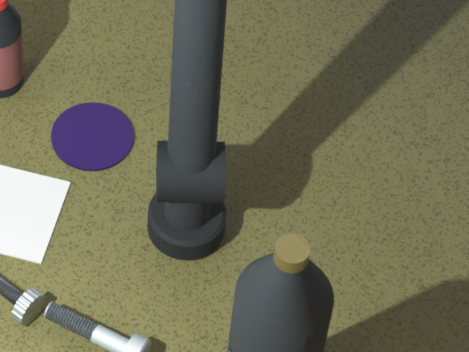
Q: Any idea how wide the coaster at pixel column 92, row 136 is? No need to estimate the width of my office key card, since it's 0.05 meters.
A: 0.09 meters
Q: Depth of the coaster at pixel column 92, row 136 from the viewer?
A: 1.91 meters
